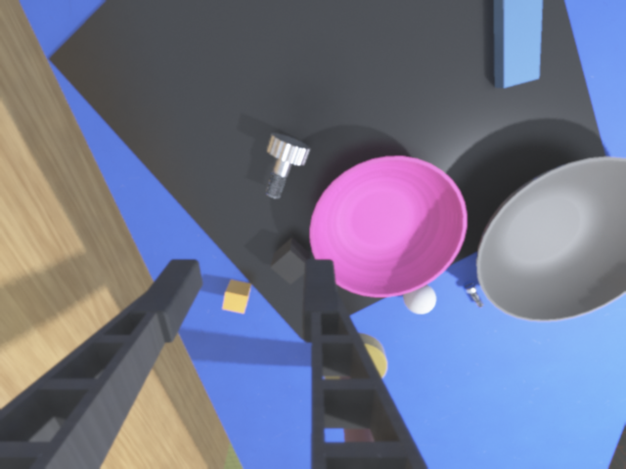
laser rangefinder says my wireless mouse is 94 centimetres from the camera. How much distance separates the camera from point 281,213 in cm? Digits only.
34.9
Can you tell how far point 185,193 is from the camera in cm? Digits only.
34
